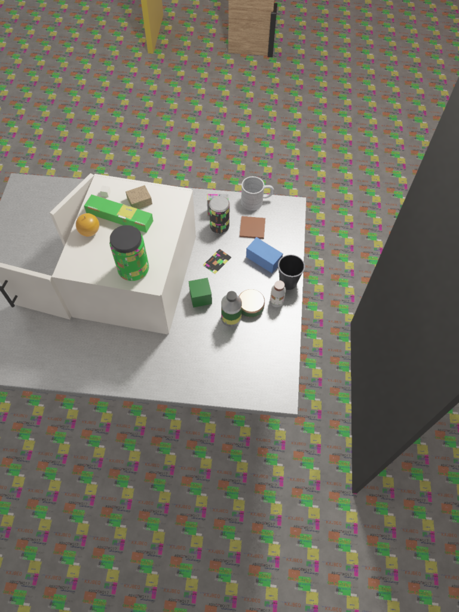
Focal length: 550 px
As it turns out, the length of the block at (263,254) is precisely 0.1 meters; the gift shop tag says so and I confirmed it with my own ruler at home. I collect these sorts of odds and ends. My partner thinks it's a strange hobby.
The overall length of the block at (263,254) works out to 0.1 meters.
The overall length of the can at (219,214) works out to 0.11 meters.
